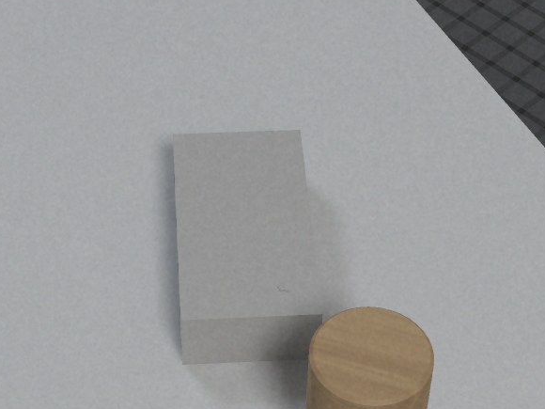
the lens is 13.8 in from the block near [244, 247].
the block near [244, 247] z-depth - 13.8 in
